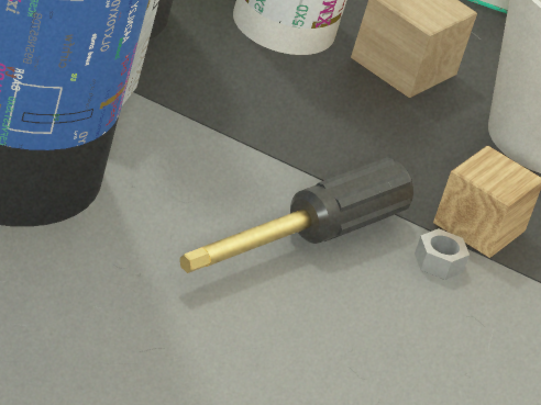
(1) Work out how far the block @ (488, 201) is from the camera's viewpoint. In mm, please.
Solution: 1228 millimetres
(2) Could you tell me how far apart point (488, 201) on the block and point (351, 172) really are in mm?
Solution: 60 millimetres
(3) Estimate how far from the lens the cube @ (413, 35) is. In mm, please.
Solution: 1308 millimetres
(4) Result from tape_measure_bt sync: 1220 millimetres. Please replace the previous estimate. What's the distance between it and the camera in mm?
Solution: 1220 millimetres
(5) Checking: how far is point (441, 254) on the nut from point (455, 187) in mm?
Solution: 31 millimetres
